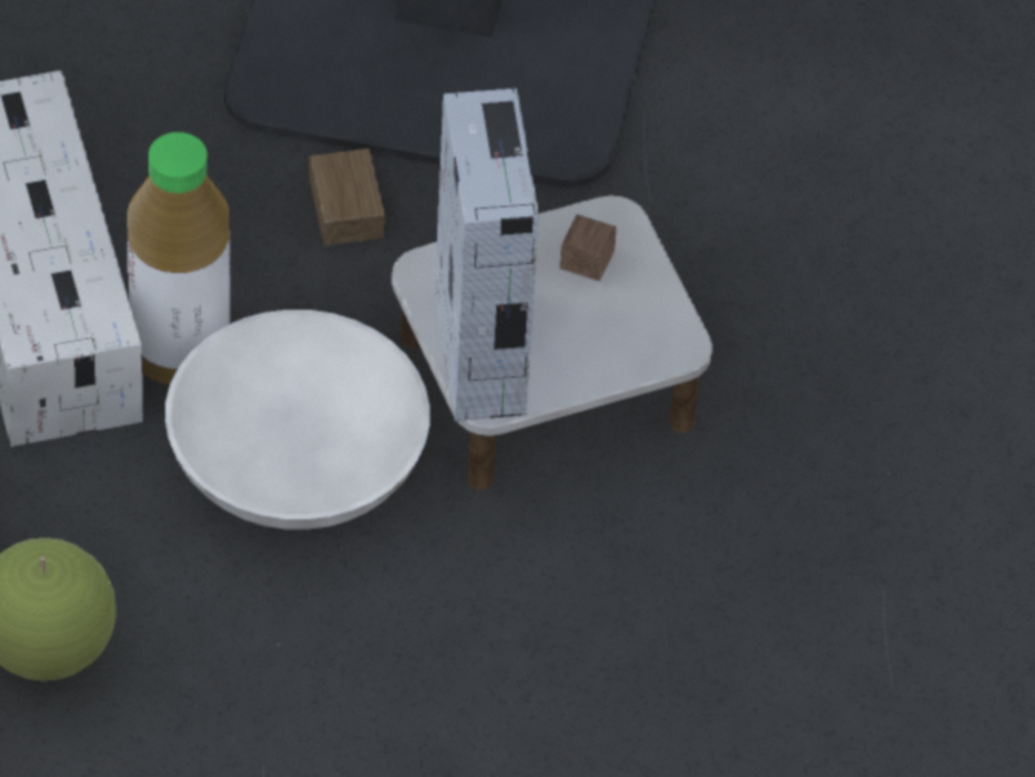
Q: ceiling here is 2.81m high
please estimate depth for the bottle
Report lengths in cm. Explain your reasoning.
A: Physical span: about 5.1 cm
Endpoints: (129, 258), (228, 258)
Span in the image = 228 - 129 = 99 px
Focal length: about 5990 px
Depth = focal length * physical span / span in the image = 5990 * 5.1 / 99 = 308.6 cm
